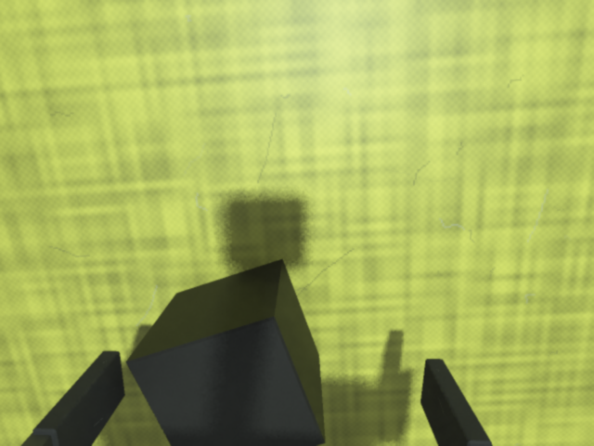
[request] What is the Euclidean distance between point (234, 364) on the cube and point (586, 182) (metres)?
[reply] 0.154m
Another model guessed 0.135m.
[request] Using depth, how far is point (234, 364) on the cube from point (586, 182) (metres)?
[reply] 0.154m
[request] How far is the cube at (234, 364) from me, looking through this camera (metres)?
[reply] 0.117m
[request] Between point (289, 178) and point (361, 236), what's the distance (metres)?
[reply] 0.039m
